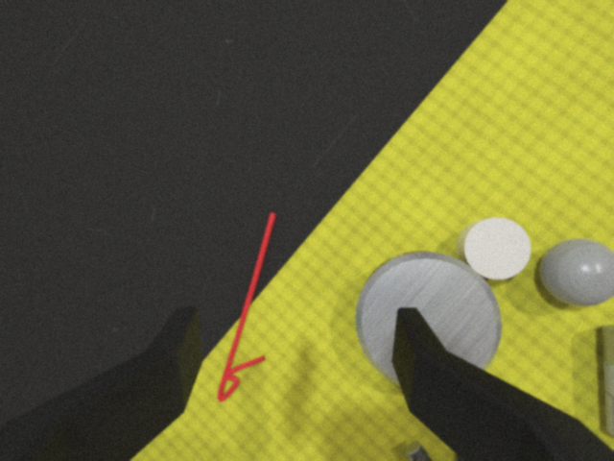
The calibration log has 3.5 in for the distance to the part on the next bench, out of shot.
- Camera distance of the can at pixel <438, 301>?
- The depth is 8.8 in.
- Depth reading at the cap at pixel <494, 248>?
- It's roughly 8.9 in from the lens.
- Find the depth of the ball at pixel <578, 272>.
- Around 8.1 in.
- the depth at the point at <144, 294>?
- 11.8 in, roughly.
